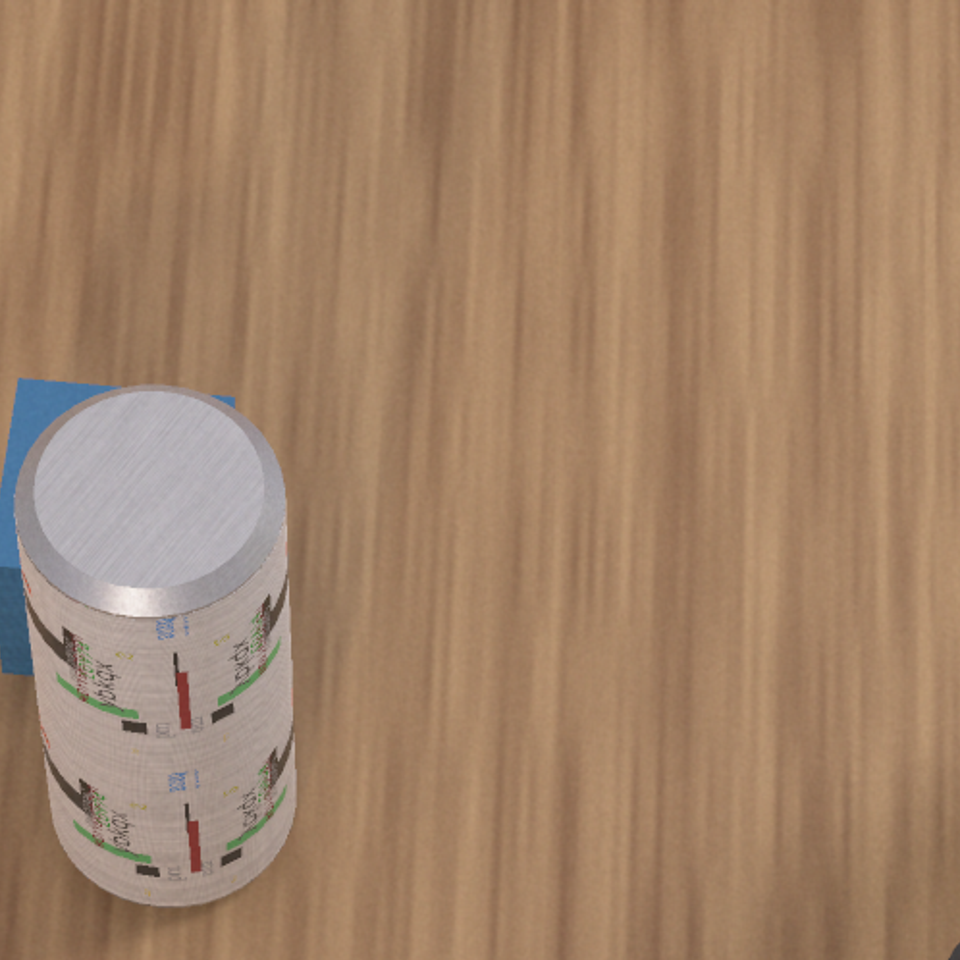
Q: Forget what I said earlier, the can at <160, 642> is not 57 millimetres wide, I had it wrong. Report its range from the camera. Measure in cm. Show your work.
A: Physical size ≈ 5.2 cm
Endpoints: (33, 656), (290, 636)
Size in the image = √((290 - 33)² + (656 - 636)²) = 258 px
Focal length ≈ 5310 px
Distance = focal length × physical size / size in the image = 5310 × 5.2 / 258 = 107.0 cm
